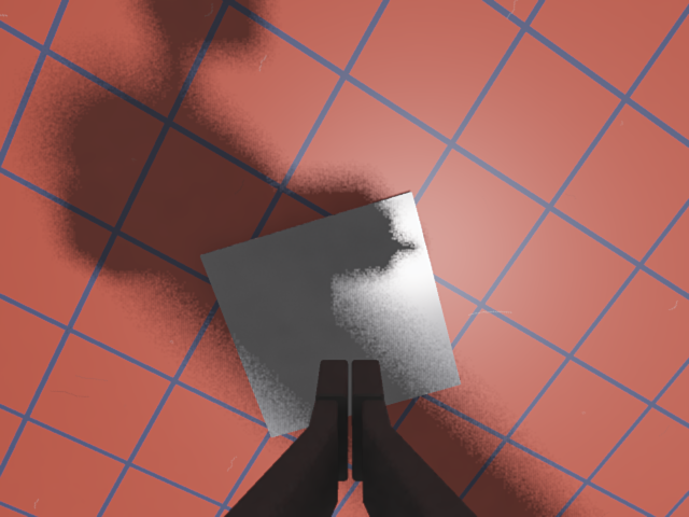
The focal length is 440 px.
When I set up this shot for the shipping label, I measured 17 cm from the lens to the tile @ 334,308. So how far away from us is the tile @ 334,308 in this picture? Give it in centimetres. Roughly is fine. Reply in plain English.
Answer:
No need to estimate: it's 17 cm.
